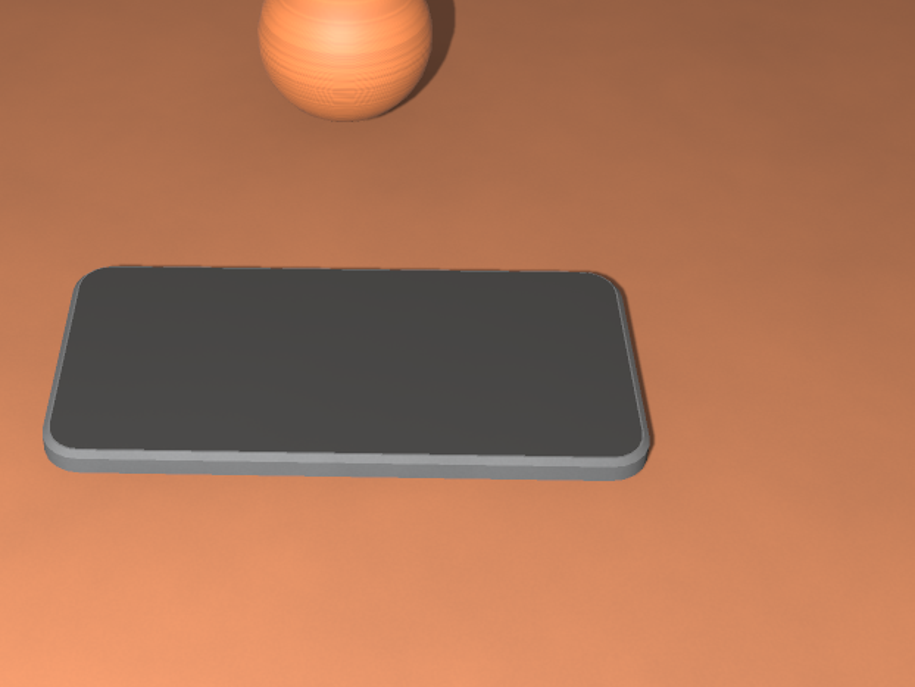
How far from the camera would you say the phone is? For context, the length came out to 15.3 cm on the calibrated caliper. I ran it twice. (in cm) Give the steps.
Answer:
Real size ≈ 15.3 cm (given)
Endpoints: (56, 368), (637, 377)
Size in pixels = √((637 − 56)² + (377 − 368)²) = 581 px
Focal length ≈ 1620 px
Distance = focal length × real size / size in pixels = 1620 × 15.3 / 581 = 42.7 cm
